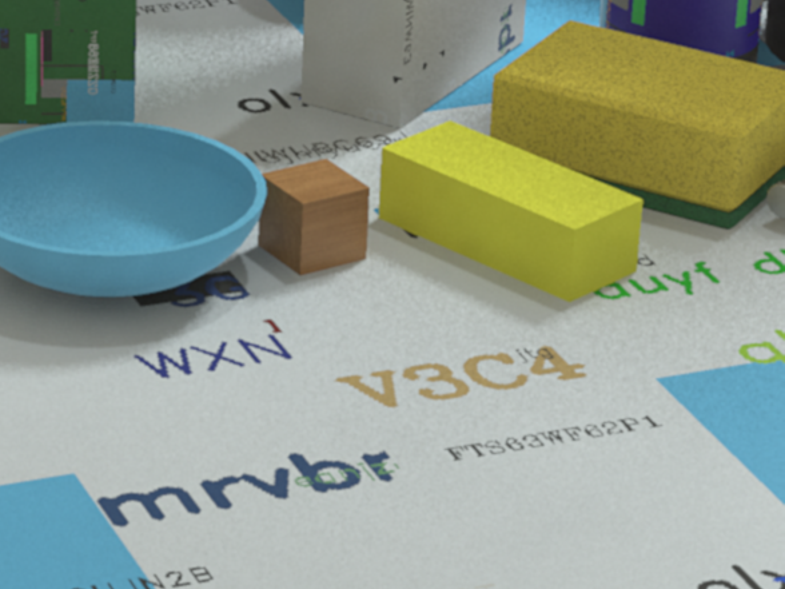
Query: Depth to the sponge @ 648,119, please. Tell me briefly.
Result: The sponge @ 648,119 sits about 48.1 in away.
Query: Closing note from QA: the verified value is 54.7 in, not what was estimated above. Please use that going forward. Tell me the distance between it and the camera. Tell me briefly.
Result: Based on your figure, 54.7 in.
